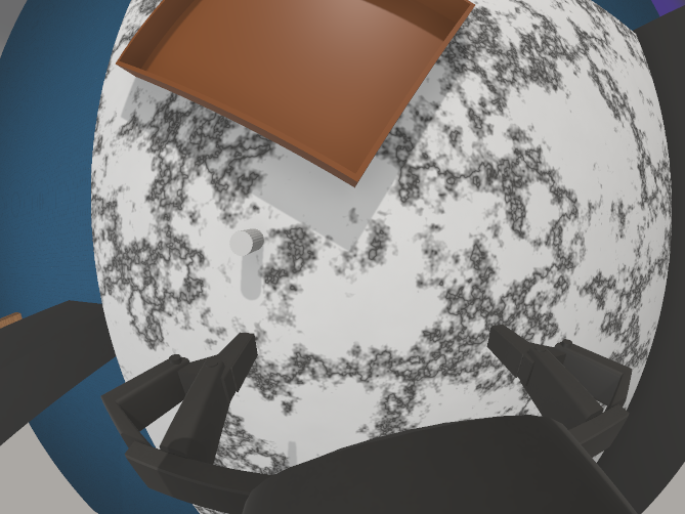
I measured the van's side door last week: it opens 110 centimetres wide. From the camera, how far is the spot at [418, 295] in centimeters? Approximately 23.7 centimetres
